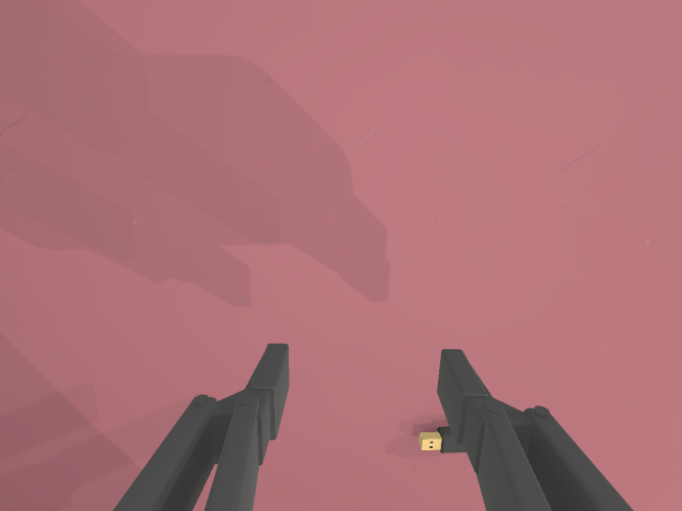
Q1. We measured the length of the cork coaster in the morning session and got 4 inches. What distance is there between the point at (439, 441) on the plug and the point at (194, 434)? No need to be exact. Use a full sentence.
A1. The Euclidean distance from the point at (439, 441) on the plug to the point at (194, 434) measures 7 inches.

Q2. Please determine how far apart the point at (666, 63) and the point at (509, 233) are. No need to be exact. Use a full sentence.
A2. The 3D distance between the point at (666, 63) and the point at (509, 233) comes to 4 inches.

